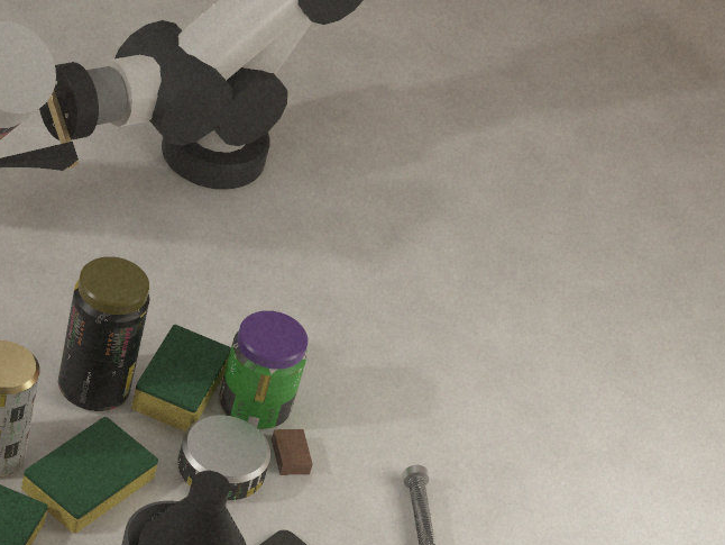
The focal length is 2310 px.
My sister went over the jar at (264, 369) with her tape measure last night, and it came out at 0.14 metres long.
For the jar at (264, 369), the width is 0.09 metres.
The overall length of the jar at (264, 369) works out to 0.14 metres.
